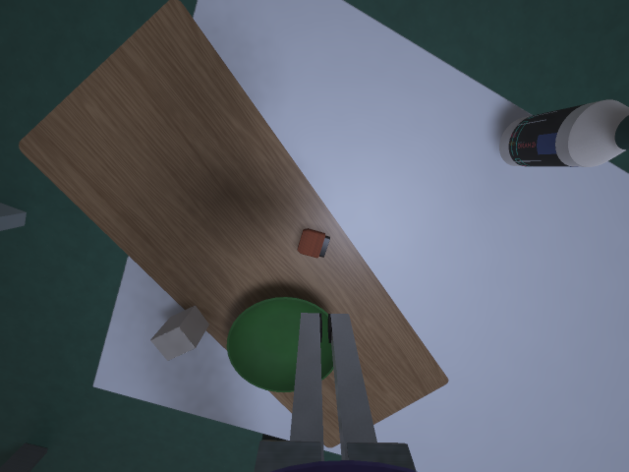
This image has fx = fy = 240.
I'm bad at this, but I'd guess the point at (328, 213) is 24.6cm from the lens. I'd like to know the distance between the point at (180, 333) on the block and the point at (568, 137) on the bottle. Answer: 47.4cm
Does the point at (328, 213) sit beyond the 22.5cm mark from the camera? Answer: yes
